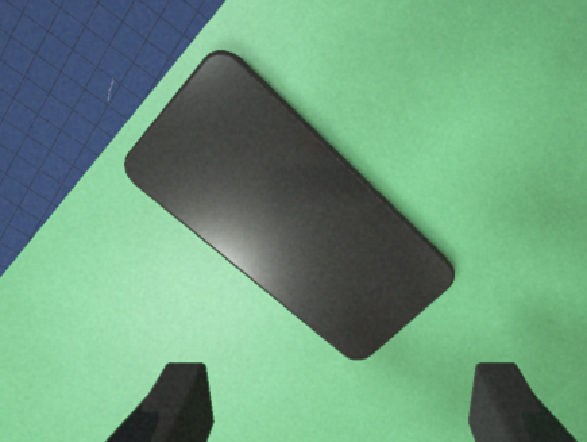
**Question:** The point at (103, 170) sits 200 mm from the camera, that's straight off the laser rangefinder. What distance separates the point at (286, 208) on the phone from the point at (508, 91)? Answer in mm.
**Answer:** 108 mm

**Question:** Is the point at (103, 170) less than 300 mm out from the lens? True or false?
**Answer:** true

